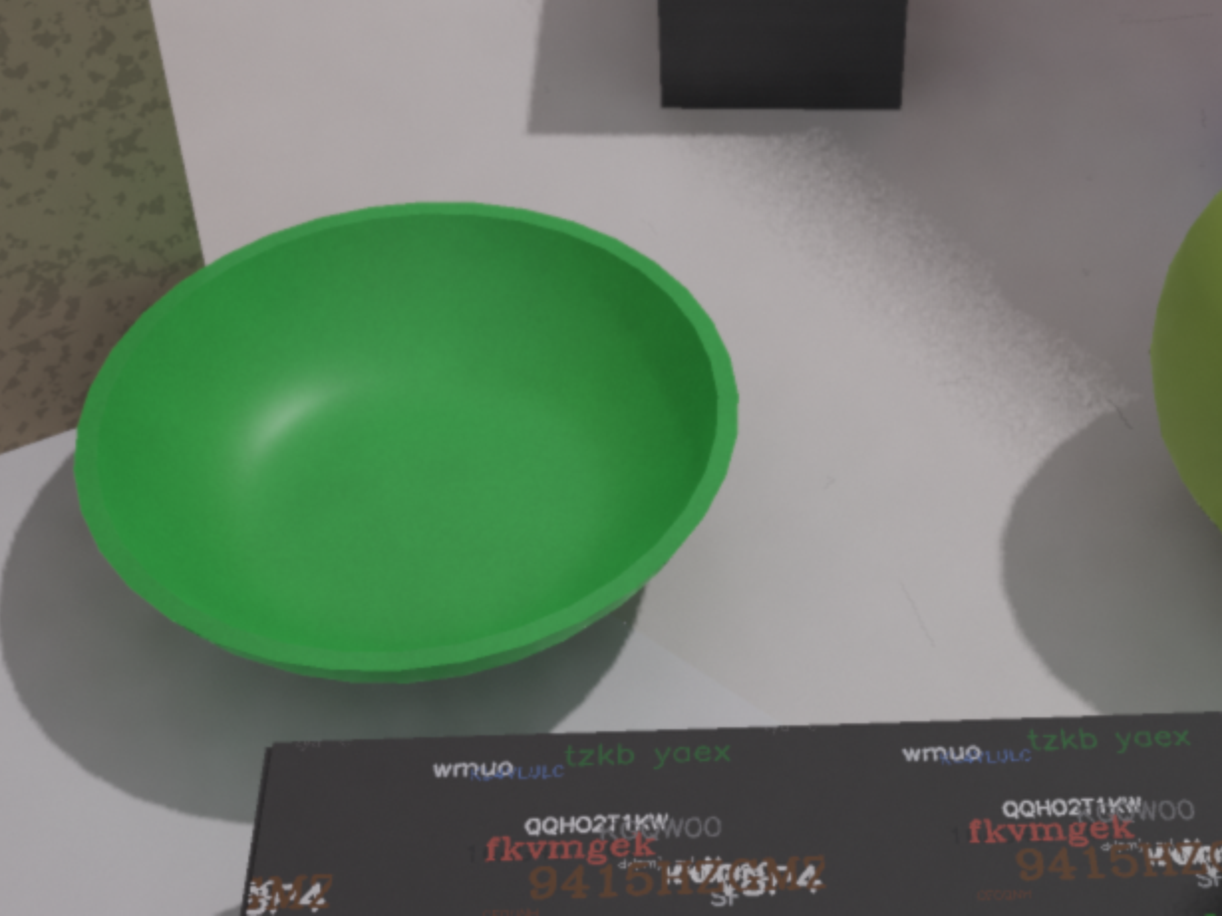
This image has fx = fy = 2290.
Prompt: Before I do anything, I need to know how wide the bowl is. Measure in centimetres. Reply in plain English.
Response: 9 cm

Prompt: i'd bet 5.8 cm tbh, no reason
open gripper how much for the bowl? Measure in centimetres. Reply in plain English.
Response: Close to 9 cm.

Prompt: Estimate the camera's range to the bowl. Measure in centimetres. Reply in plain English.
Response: It's roughly 34.7 cm from the lens.

